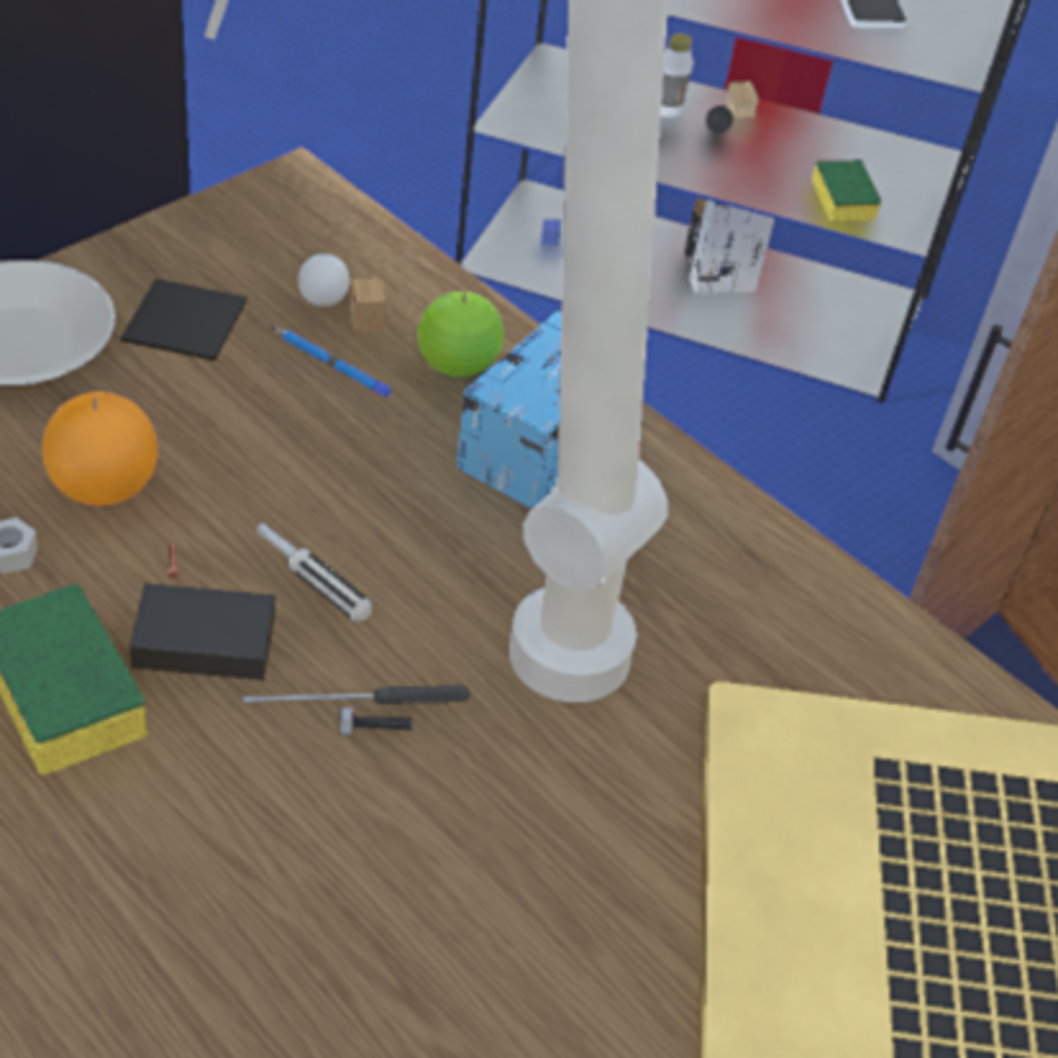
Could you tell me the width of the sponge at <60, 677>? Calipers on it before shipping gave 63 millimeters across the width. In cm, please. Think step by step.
Physical size ≈ 6.3 cm (as stated)
There's nothing to calculate: the width is 6.3 cm.
